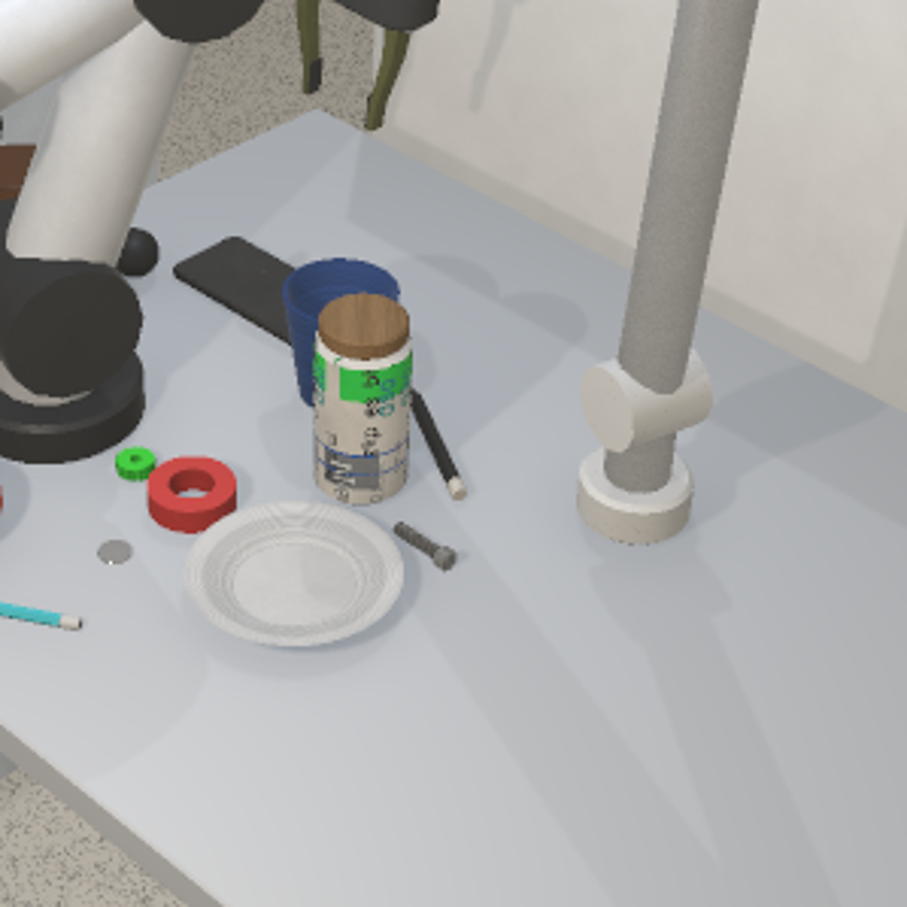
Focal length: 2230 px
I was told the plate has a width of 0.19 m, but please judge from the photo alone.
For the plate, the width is 0.14 m.
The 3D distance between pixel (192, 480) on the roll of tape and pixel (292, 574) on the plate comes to 0.12 m.
